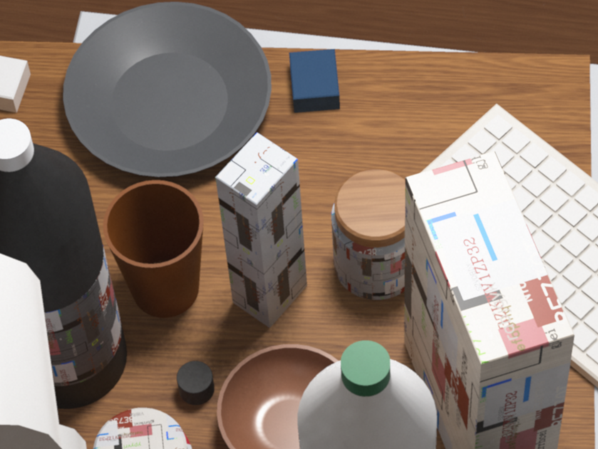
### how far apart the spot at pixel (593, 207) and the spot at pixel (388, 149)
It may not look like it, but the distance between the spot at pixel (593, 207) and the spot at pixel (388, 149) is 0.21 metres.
0.21 metres, as you mentioned.

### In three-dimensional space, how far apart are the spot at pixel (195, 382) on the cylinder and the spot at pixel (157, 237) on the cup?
It comes to 0.15 metres.

